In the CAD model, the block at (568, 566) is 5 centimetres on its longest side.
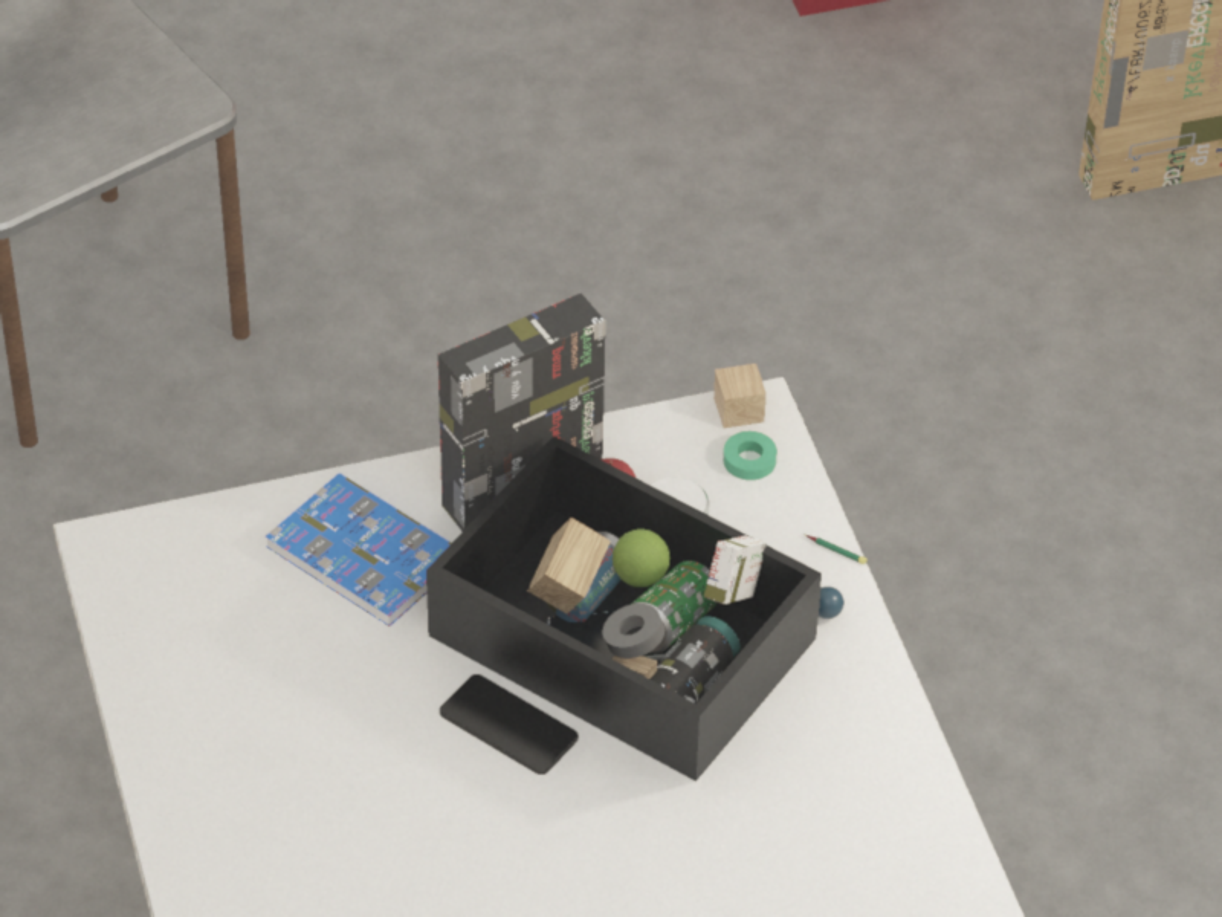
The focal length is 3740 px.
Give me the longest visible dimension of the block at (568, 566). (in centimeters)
5 centimetres

